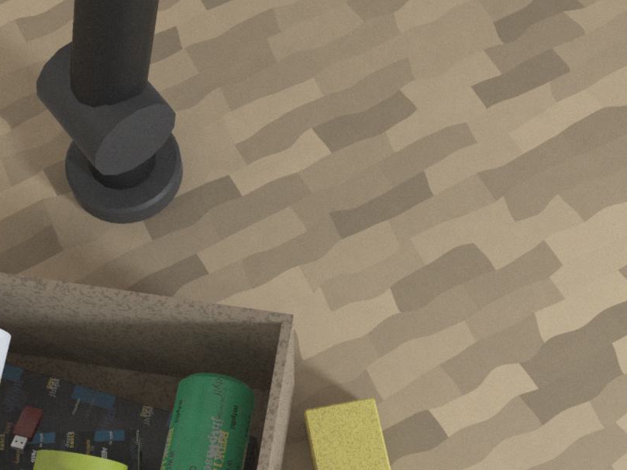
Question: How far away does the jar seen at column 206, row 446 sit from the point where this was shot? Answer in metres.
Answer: 0.993

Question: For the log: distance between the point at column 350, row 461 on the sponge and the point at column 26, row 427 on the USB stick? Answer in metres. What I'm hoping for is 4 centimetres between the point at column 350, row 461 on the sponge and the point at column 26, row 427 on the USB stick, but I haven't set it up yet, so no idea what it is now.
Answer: 0.322

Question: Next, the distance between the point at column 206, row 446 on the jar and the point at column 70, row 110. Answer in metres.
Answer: 0.377

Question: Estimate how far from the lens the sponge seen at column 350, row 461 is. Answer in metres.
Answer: 1.142

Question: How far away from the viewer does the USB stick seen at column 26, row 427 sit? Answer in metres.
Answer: 1.046

